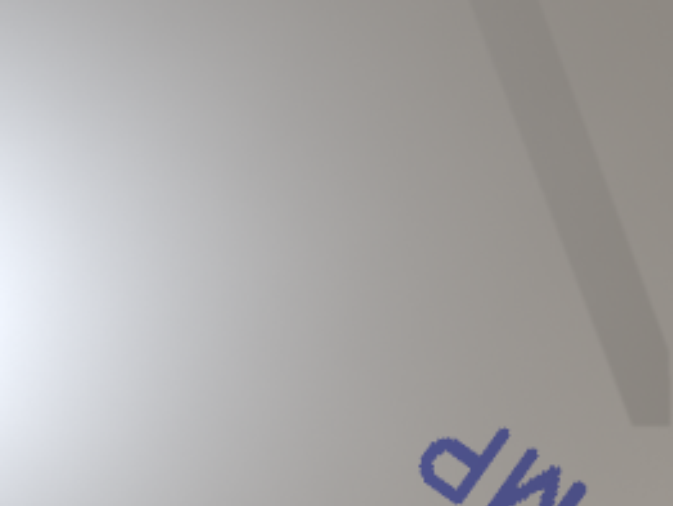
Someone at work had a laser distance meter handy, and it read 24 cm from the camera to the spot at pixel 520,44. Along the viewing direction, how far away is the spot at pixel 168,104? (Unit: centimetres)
24.9 cm
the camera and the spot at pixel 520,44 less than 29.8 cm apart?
yes
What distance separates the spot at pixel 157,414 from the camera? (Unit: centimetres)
24.5 cm
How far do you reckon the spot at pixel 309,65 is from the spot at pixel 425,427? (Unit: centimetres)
7.5 cm
